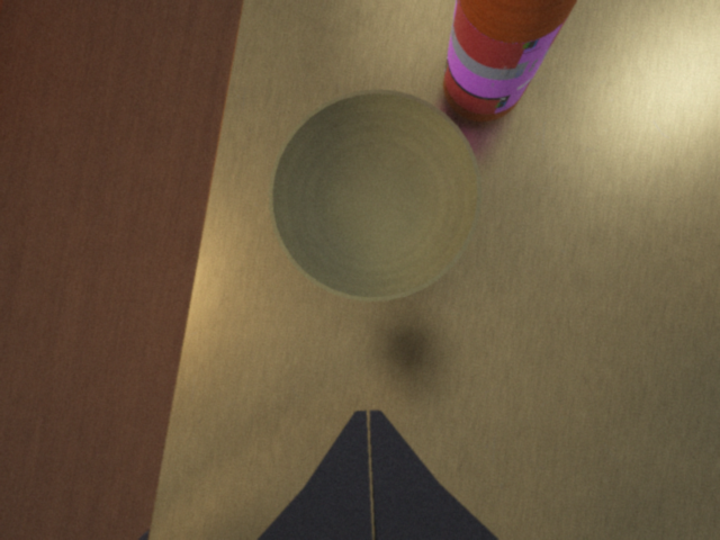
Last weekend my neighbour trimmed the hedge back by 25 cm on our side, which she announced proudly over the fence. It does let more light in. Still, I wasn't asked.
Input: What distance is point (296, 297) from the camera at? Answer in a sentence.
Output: The camera sees point (296, 297) at a depth of 34.9 cm.
